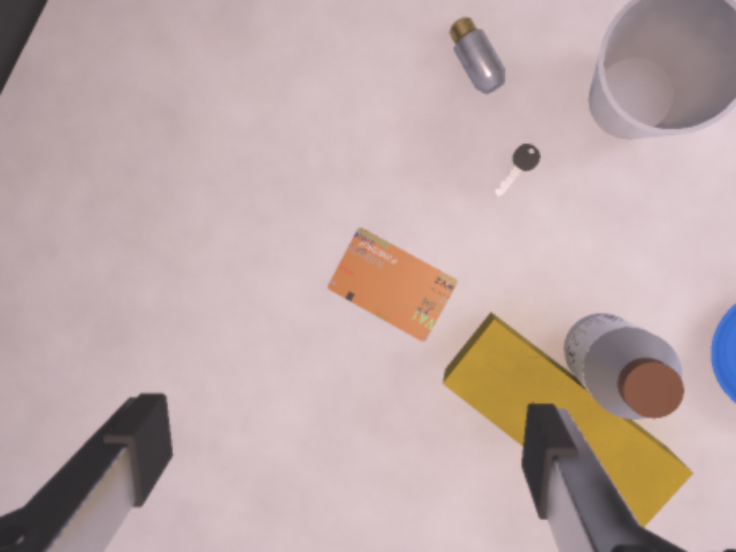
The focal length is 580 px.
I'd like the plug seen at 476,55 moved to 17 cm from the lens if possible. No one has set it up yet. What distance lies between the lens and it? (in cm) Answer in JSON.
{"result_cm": 39.4}

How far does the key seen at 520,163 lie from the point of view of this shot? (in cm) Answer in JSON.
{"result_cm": 41.3}

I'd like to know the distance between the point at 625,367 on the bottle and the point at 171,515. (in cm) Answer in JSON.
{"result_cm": 37.6}

